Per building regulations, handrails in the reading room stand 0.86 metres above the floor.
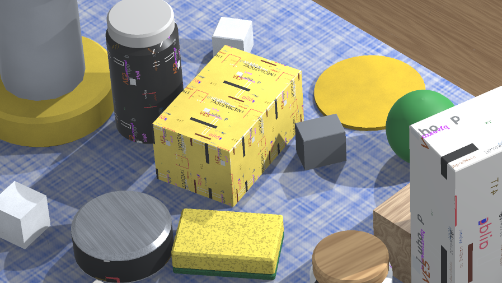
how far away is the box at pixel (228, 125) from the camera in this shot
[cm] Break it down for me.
Actual size: about 14.2 cm
Endpoints: (176, 185), (279, 63)
Size in pixels = sqrt((279 - 176)^2 + (185 - 63)^2) = 160 px
Focal length: about 2450 px
Depth = focal length * actual size / size in pixels = 2450 * 14.2 / 160 = 217.4 cm
